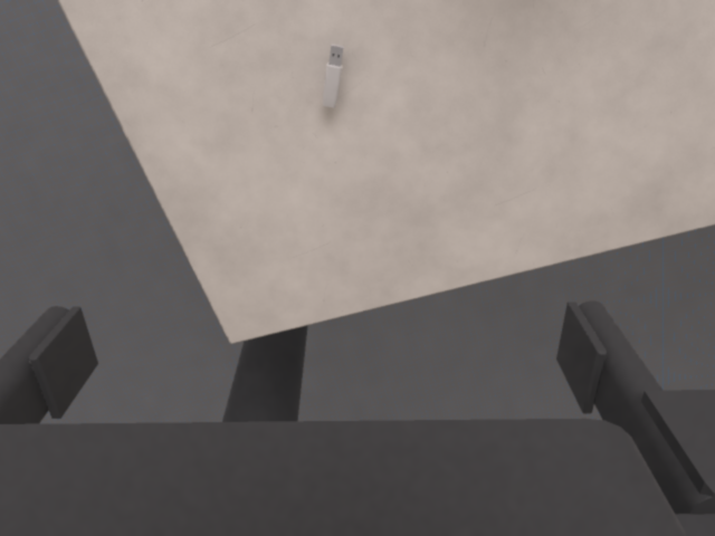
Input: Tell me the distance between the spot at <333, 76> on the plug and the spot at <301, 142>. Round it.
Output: 6 cm.
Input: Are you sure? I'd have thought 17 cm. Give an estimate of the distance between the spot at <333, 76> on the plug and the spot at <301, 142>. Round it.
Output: 6 cm.
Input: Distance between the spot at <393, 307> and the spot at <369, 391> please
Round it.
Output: 32 cm.
